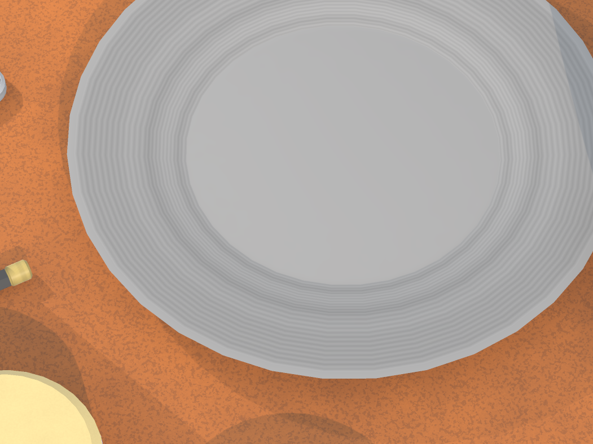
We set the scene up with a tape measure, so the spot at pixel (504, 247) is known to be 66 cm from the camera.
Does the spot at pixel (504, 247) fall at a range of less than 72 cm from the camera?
Yes

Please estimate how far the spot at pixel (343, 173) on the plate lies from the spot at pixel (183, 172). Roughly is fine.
Around 6 cm

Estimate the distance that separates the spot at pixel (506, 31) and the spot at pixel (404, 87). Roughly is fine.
Around 5 cm

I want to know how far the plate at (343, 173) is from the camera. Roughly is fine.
Around 68 cm

